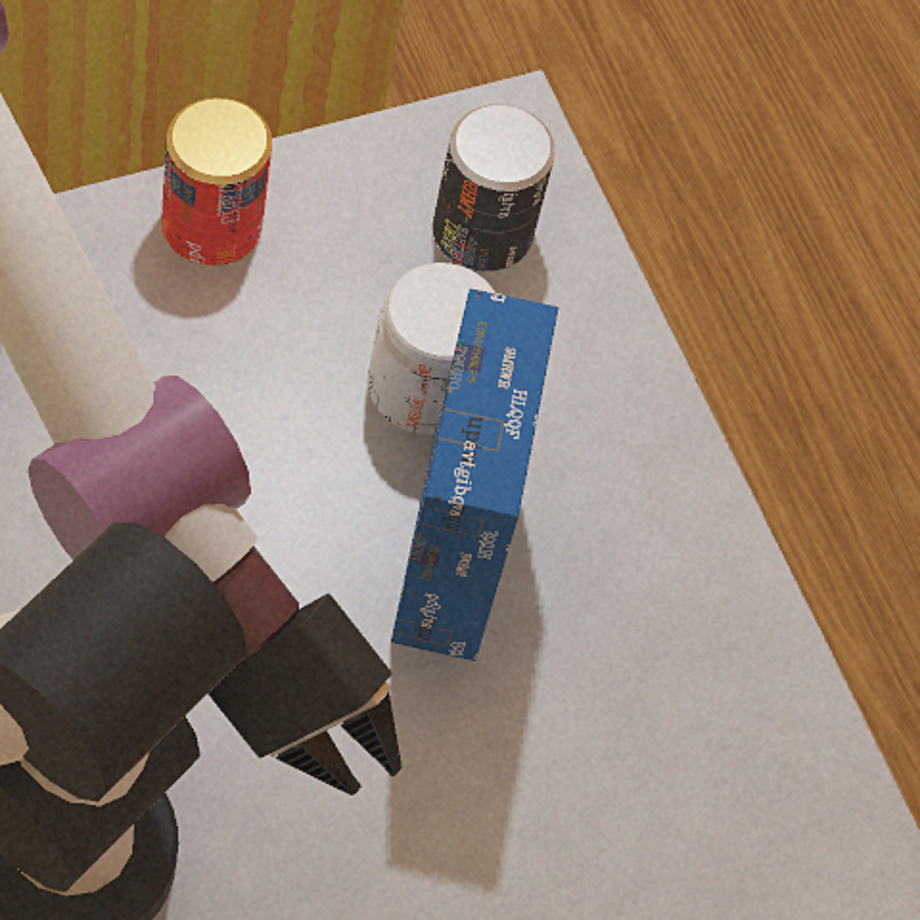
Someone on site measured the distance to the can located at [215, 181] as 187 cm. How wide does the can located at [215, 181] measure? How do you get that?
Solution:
Depth ≈ 187.0 cm (as stated)
Edges: (164, 176), (265, 187)
Apparent size = √((265 − 164)² + (187 − 176)²) = 102 px
Focal length ≈ 2900 px
Real size = depth × apparent size ÷ focal length = 187.0 × 102 ÷ 2900 = 6.6 cm
